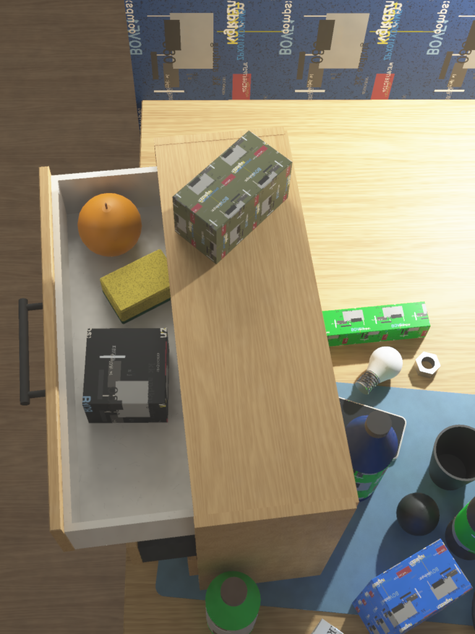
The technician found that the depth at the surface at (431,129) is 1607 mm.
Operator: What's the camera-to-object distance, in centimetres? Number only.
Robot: 160.7
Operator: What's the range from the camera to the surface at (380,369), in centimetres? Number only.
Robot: 133.2
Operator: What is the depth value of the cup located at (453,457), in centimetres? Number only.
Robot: 131.1
